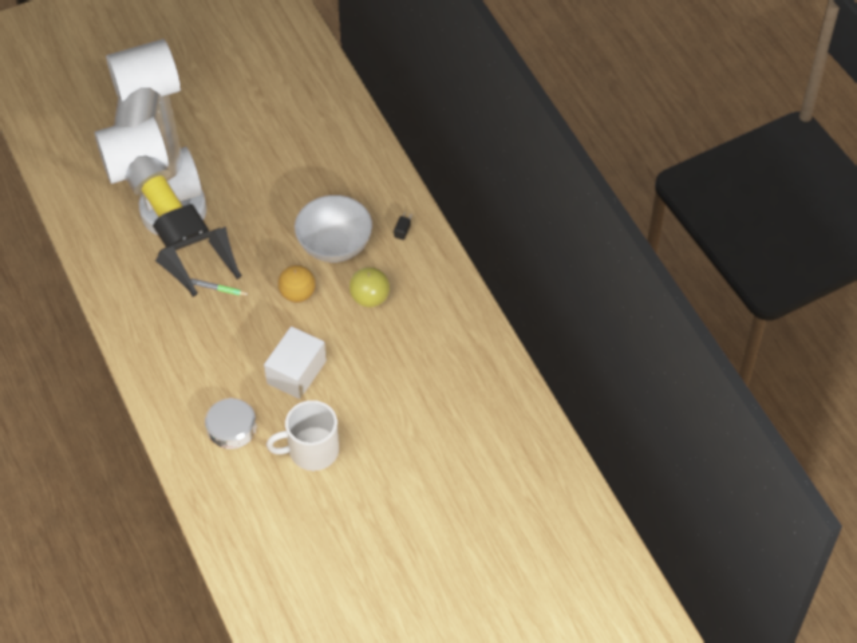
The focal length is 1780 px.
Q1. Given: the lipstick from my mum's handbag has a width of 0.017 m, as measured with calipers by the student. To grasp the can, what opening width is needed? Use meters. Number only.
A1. 0.08

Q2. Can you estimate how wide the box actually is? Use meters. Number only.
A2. 0.08

